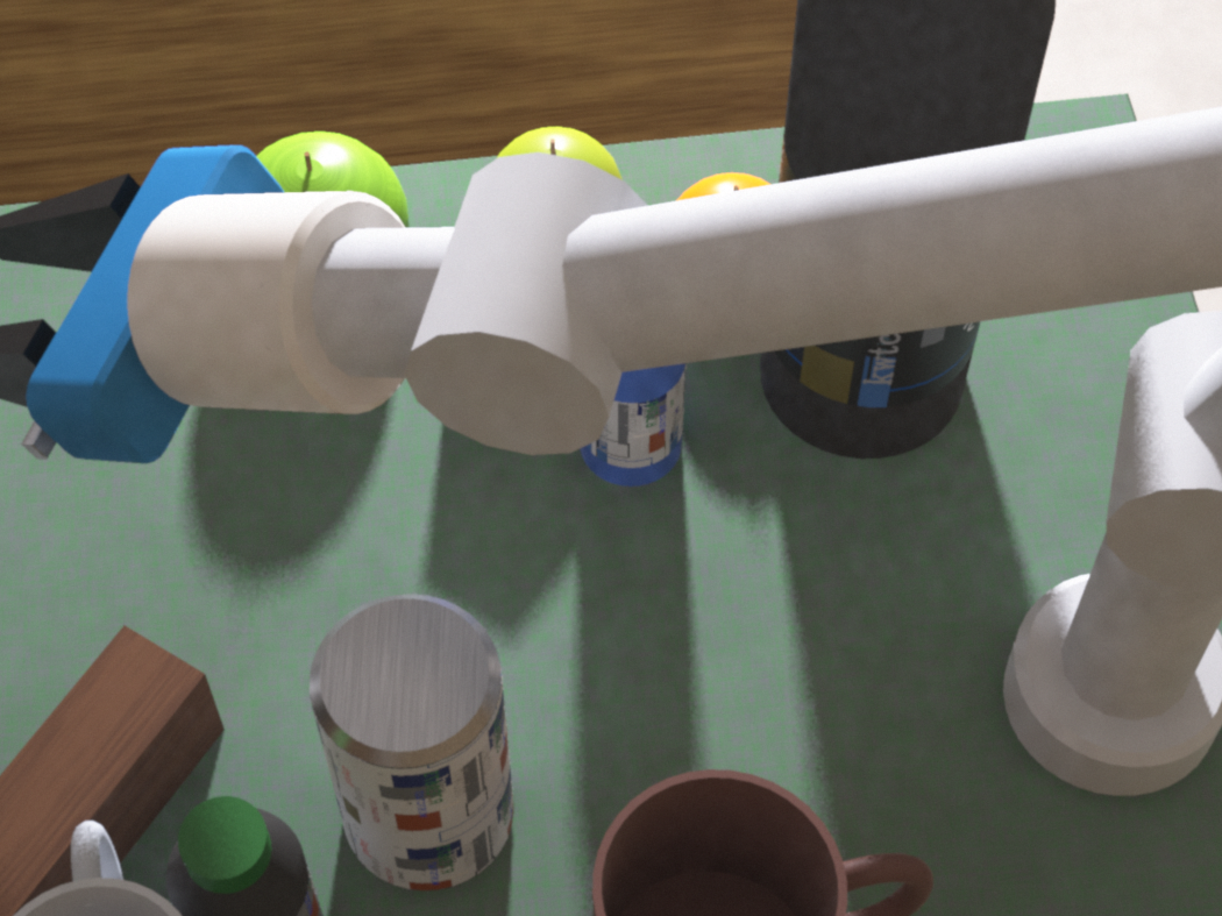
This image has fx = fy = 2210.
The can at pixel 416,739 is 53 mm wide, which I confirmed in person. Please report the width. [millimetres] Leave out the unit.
53
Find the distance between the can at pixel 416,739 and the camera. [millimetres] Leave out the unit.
617
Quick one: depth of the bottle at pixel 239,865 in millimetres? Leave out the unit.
616
